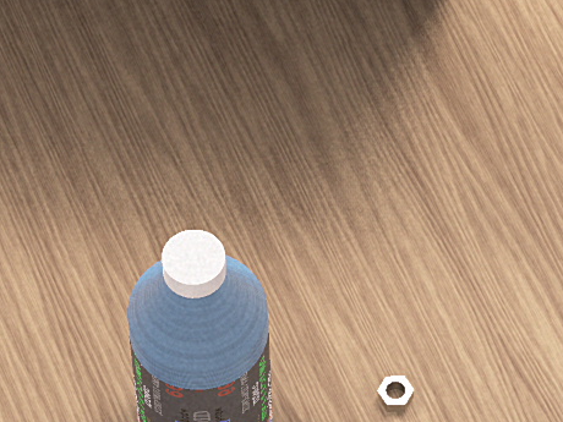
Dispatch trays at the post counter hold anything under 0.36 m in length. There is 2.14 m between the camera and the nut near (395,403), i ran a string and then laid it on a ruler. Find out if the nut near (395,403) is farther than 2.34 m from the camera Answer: no
